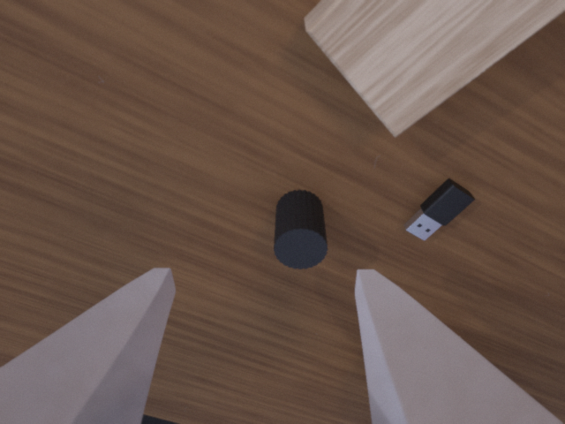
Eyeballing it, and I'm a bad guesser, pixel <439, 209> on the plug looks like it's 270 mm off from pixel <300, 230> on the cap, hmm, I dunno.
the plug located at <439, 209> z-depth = 167 mm
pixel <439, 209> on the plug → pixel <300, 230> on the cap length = 66 mm
